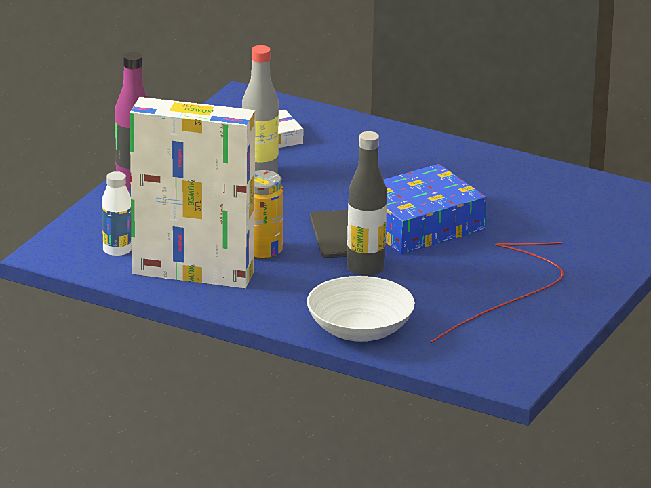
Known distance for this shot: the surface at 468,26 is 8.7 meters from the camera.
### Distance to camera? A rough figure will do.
8.7 meters.

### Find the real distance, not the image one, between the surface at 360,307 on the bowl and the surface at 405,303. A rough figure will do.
0.1 meters.

